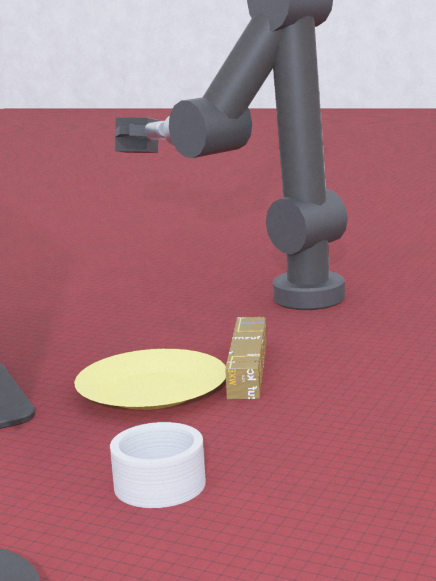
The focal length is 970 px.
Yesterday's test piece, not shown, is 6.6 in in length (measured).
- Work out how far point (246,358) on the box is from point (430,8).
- Roughly 113.4 in
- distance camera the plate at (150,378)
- Roughly 49.5 in
